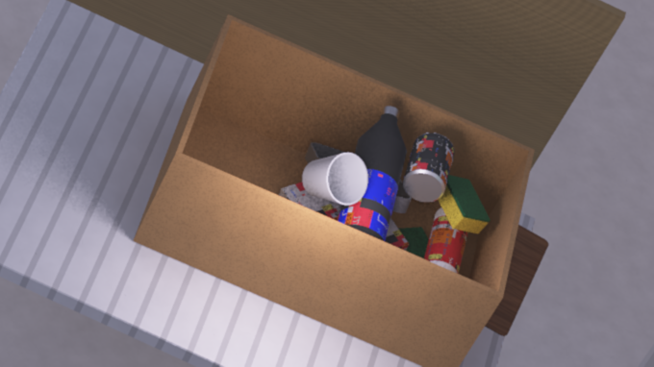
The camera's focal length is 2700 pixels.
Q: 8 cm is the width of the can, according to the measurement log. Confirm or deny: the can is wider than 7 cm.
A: Yes.
